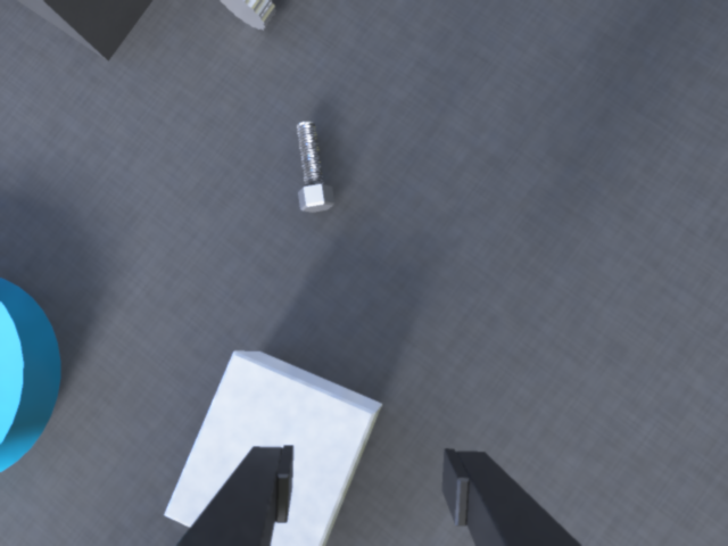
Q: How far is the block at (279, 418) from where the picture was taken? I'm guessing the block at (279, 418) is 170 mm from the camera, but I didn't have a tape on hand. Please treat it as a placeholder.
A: 163 mm.
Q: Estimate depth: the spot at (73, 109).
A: 210 mm.
